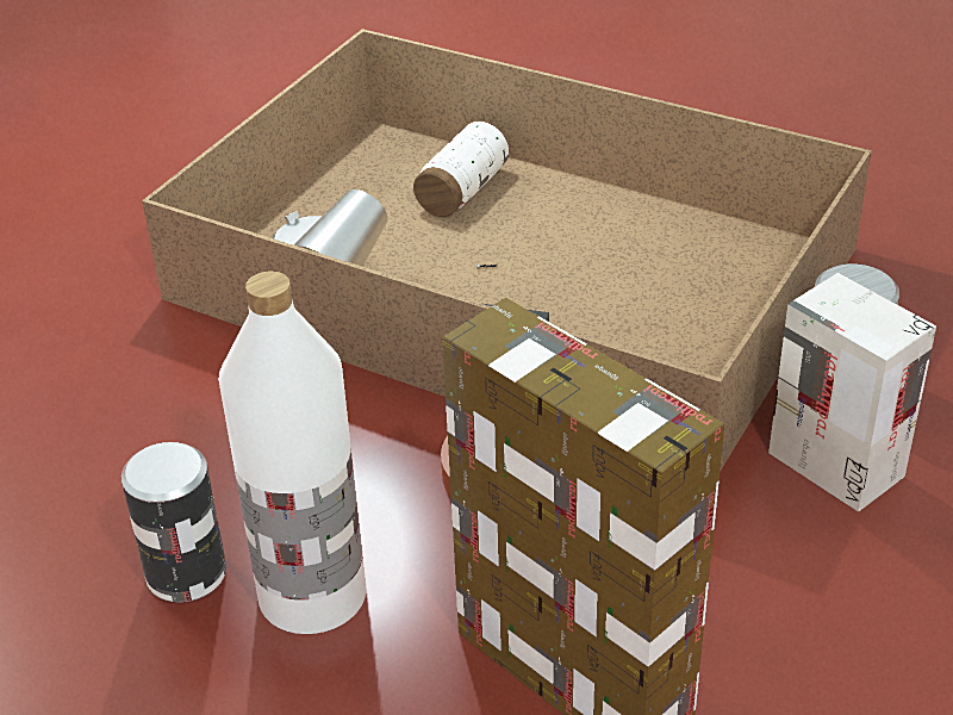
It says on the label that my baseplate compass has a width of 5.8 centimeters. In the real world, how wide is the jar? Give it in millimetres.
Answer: 56 millimetres
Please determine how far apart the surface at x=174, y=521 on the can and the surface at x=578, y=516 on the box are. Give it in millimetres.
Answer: 348 millimetres
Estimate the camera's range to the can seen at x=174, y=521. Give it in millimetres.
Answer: 1153 millimetres
